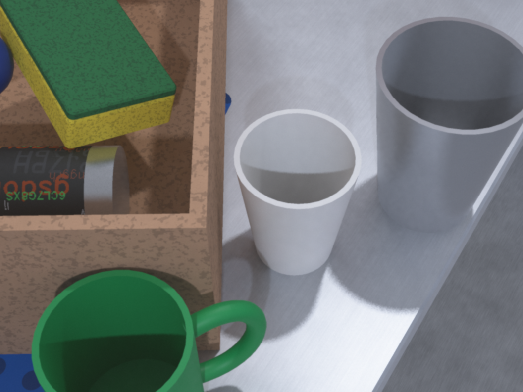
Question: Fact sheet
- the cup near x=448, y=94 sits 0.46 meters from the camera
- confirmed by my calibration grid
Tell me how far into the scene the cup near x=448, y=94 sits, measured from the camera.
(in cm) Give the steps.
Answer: Distance ≈ 46.0 cm (given)
So the depth is 46.0 cm.
